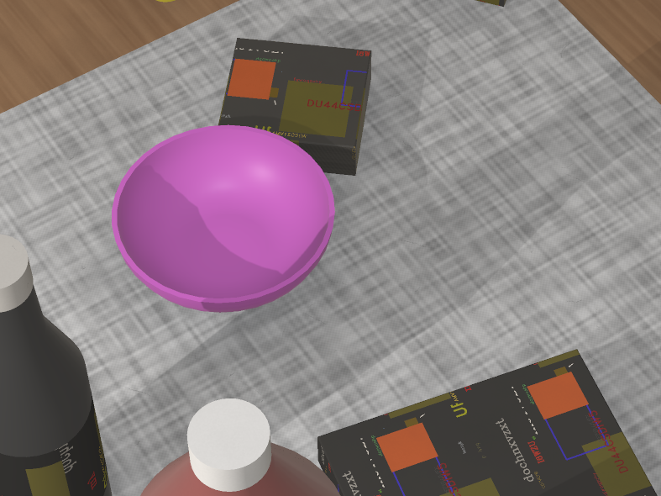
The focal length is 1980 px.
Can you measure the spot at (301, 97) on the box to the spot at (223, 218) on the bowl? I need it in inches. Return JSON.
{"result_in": 3.5}
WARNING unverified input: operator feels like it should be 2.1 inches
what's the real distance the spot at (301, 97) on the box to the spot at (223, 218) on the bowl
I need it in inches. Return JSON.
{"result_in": 3.5}
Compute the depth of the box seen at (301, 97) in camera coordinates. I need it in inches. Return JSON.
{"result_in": 46.5}
